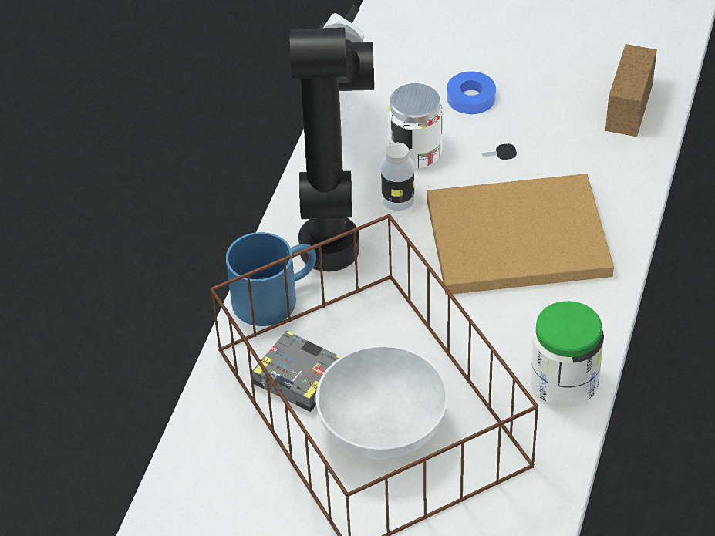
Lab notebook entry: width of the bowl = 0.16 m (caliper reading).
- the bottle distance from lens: 2.44 m
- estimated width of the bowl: 0.16 m
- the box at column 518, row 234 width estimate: 0.23 m
